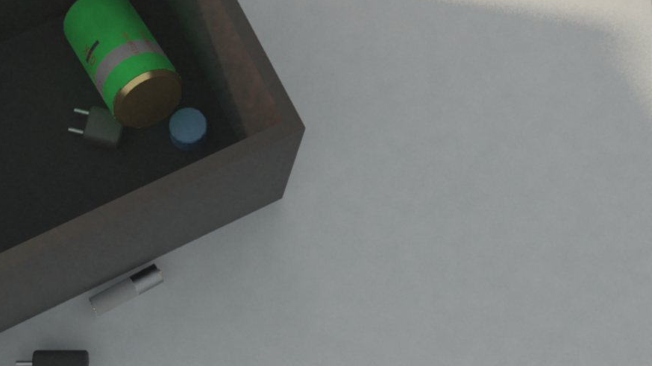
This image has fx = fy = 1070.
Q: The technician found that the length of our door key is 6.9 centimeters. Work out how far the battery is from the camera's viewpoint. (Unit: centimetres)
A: Around 92.6 centimeters
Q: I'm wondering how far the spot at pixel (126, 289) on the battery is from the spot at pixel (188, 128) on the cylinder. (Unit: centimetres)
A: Around 15.3 centimeters
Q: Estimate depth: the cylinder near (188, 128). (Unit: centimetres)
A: Around 95.4 centimeters
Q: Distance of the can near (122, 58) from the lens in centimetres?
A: Around 89.9 centimeters
